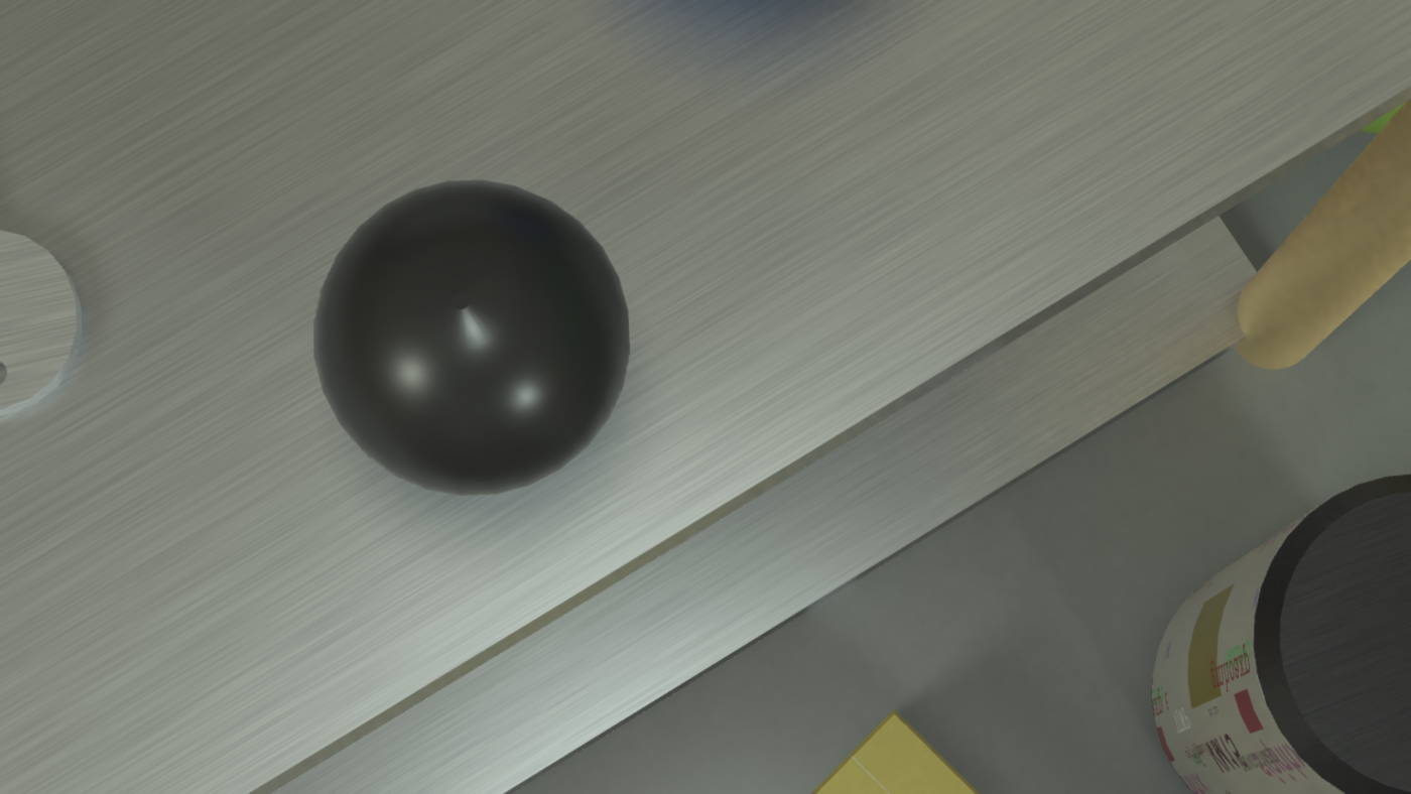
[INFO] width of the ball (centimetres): 4.2
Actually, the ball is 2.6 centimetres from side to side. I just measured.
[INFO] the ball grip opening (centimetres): 2.6
